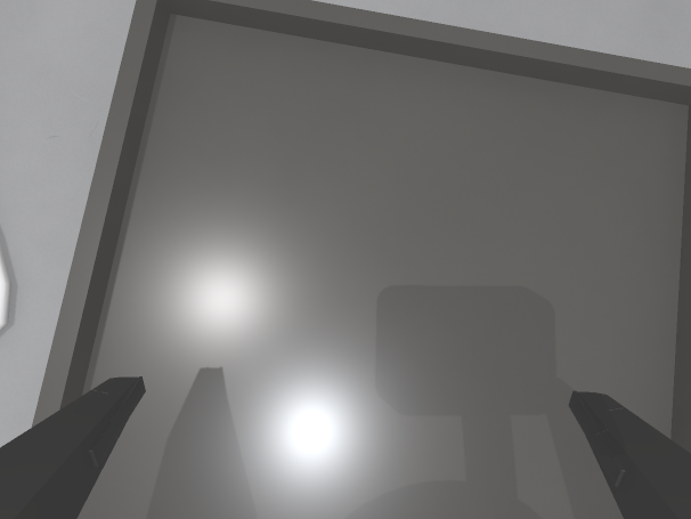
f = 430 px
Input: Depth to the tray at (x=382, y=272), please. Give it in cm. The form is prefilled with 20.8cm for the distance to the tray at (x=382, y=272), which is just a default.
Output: Roughly 15.3cm.
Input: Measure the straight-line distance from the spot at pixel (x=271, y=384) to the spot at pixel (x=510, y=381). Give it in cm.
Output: Around 8.2cm.
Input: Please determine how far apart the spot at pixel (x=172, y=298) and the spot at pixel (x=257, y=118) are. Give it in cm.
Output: Estimated: 7.1cm.
